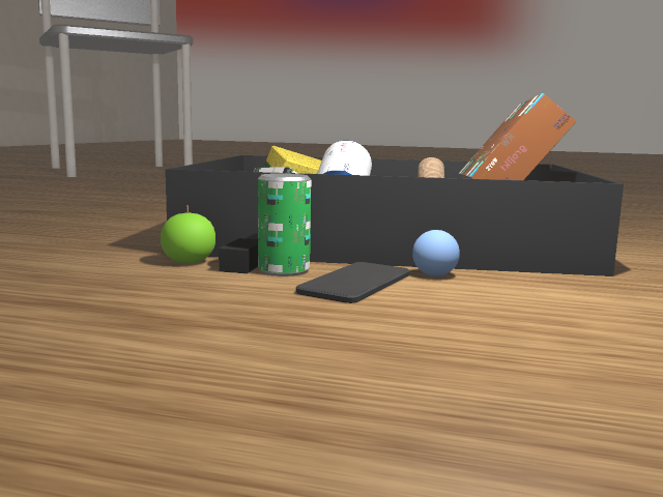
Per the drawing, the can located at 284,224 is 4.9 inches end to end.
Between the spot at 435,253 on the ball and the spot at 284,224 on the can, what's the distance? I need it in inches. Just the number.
7.4
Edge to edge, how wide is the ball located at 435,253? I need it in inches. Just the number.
2.2
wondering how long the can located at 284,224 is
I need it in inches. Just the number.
4.9
